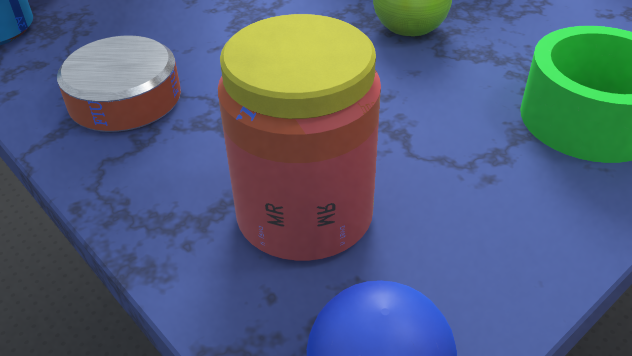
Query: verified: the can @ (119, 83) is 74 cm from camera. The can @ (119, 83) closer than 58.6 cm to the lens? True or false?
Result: False.
